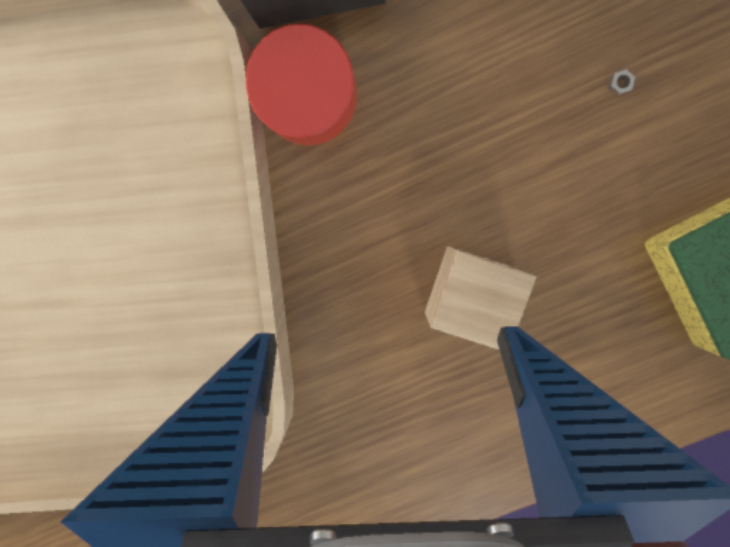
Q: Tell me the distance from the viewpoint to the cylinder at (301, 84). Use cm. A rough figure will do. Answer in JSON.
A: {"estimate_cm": 21}
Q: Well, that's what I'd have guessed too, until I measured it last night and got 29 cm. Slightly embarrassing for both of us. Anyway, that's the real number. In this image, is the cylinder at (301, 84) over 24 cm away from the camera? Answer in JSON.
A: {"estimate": true}
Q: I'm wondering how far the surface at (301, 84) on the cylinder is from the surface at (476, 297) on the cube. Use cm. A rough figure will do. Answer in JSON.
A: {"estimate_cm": 17}
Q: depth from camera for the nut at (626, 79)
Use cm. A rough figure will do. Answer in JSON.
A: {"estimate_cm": 31}
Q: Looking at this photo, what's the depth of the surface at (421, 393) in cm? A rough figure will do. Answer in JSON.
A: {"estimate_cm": 35}
